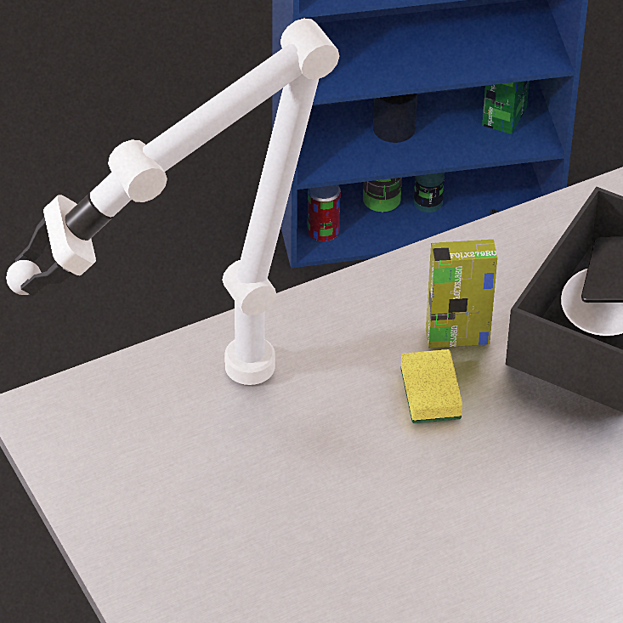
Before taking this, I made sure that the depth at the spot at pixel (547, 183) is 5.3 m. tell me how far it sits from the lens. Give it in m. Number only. 5.3
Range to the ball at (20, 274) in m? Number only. 3.4
